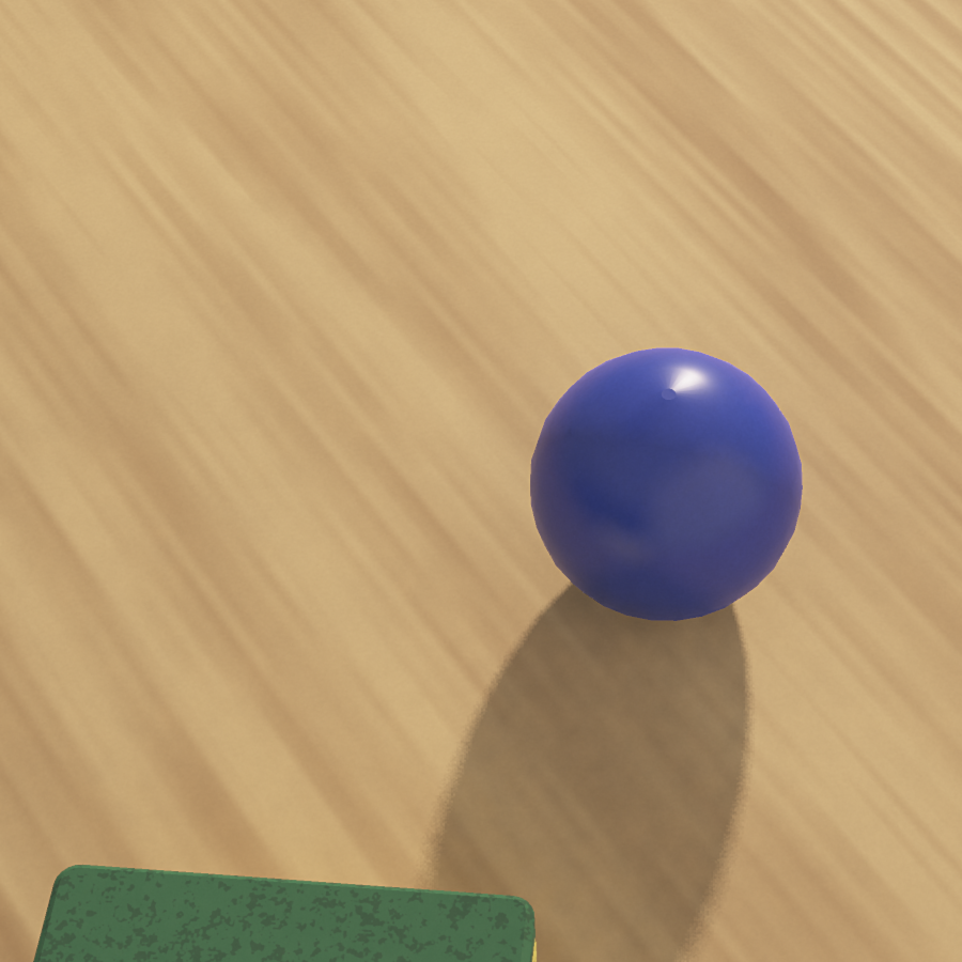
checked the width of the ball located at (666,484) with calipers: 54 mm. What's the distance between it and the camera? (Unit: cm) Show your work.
Physical size = 5.4 cm (as stated)
Edges: (530, 484), (802, 484)
Apparent size = 802 - 530 = 272 px
Focal length: about 2420 px
Distance = focal length * physical size / apparent size = 2420 * 5.4 / 272 = 48.0 cm
